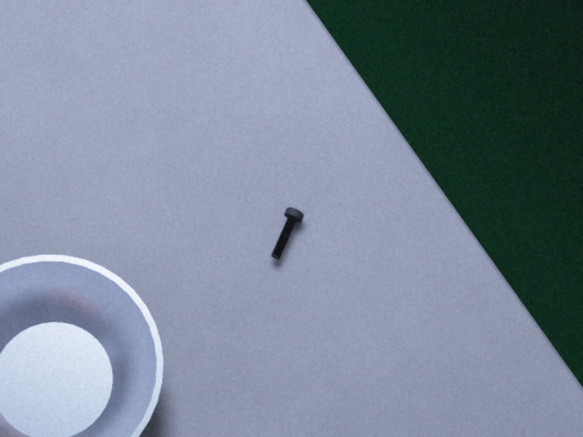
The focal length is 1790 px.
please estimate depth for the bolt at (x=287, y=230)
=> Approx. 89cm.
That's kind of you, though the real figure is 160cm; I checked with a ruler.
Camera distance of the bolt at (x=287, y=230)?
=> 160cm.
